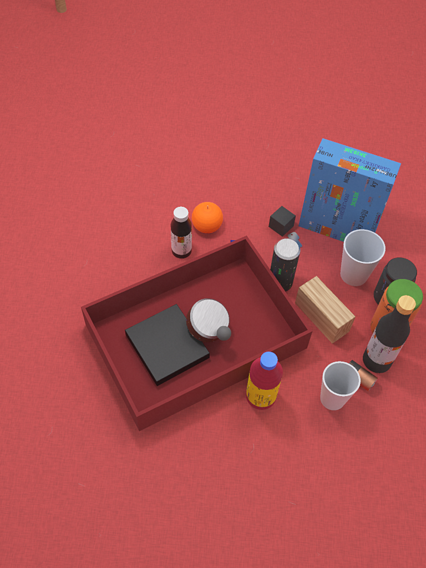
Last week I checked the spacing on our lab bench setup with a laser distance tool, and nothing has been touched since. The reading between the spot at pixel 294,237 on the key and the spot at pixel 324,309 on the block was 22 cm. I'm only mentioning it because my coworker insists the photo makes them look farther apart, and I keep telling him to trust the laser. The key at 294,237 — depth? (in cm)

148 cm.

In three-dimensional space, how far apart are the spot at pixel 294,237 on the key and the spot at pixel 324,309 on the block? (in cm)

22 cm.

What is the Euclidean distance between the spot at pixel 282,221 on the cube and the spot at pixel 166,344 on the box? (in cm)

37 cm.

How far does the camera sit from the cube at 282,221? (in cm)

146 cm.

